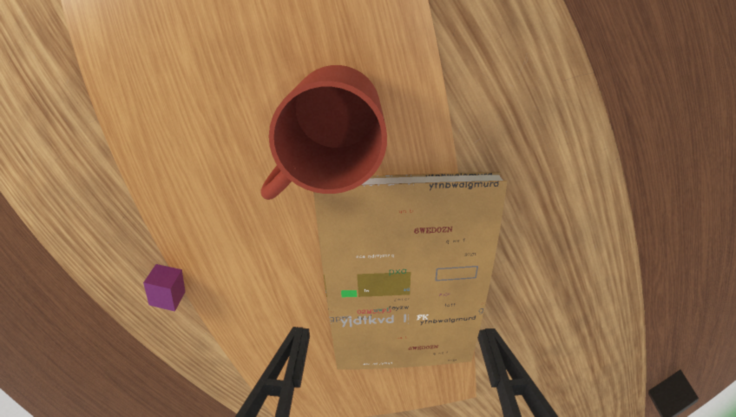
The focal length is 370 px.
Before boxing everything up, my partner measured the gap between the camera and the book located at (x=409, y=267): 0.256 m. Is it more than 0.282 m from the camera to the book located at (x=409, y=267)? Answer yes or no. No
